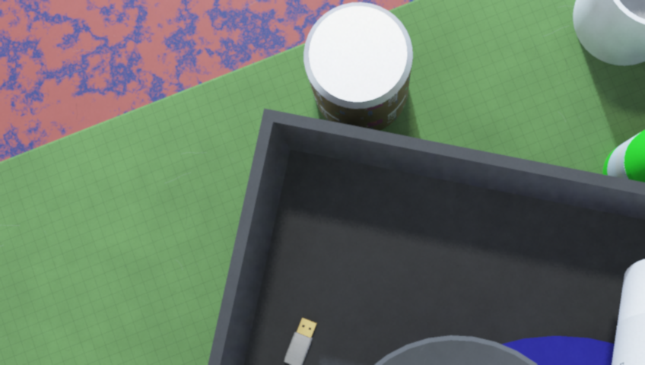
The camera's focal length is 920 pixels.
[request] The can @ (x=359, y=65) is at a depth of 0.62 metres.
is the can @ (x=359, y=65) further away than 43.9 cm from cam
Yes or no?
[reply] Yes
